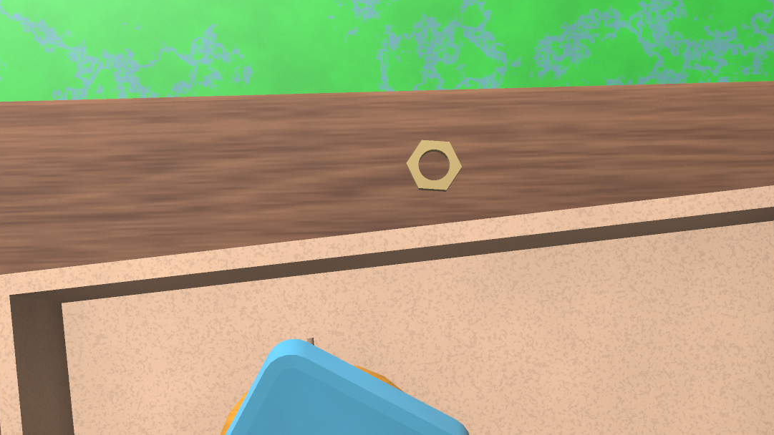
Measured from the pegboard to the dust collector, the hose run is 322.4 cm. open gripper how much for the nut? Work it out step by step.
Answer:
Distance from the camera ≈ 87.1 cm
Endpoints: (412, 176), (455, 155)
Span in the image = √((455 - 412)² + (176 - 155)²) = 48 px
Focal length ≈ 2190 px
Real span = distance from the camera · span in the image / focal length = 87.1 · 48 / 2190 = 1.9 cm
